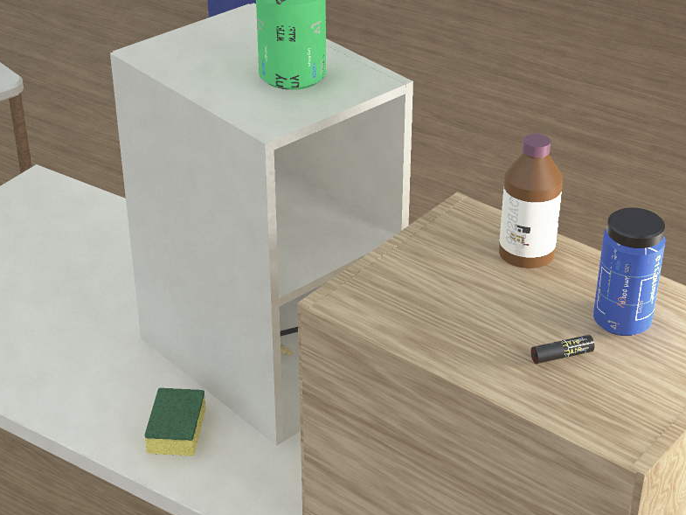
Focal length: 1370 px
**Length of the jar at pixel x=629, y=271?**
0.14 meters or so.

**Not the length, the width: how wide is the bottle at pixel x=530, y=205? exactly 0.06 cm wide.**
0.06 cm can't be right. It looks like about 0.06 meters.

